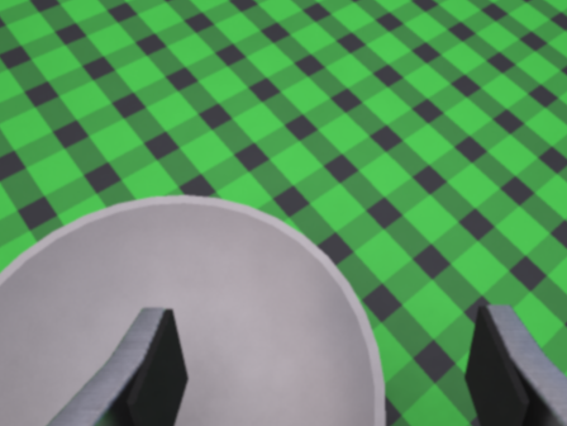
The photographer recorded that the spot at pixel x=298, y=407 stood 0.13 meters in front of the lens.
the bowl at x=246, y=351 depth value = 0.139 meters
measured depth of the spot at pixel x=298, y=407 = 0.13 meters
